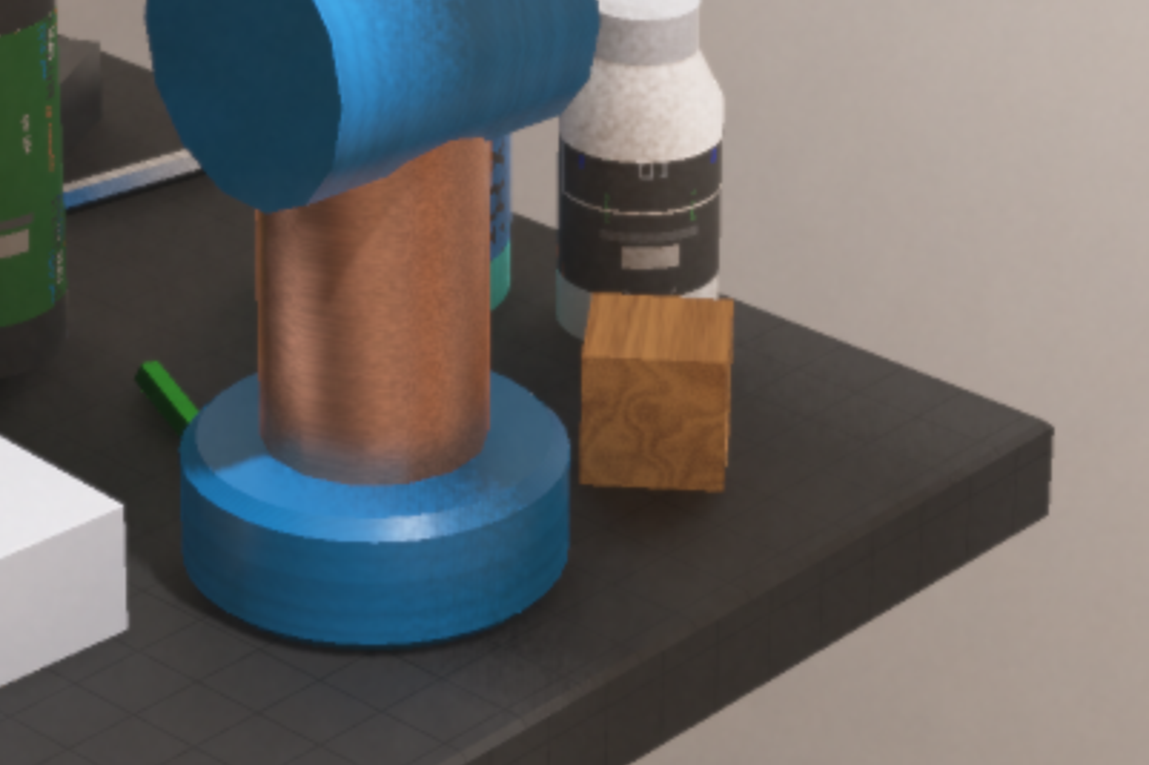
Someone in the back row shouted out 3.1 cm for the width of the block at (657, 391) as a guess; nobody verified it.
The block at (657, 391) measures 3.6 cm across.
